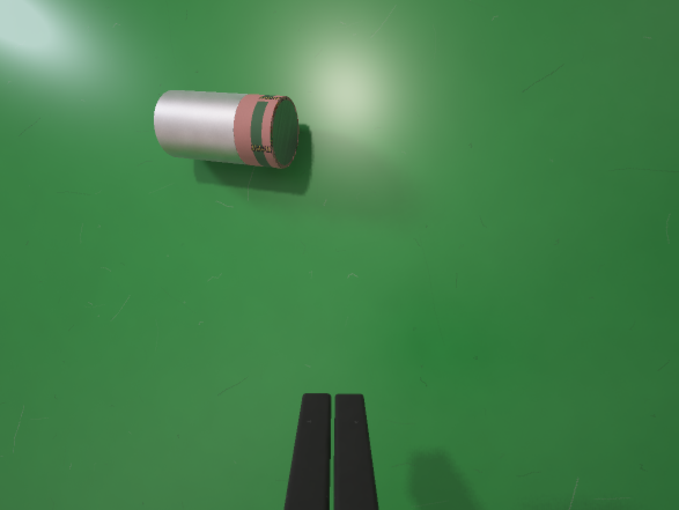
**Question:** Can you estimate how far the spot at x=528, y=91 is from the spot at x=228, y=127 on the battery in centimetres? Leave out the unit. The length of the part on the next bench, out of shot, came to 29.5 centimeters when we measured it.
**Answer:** 13.5

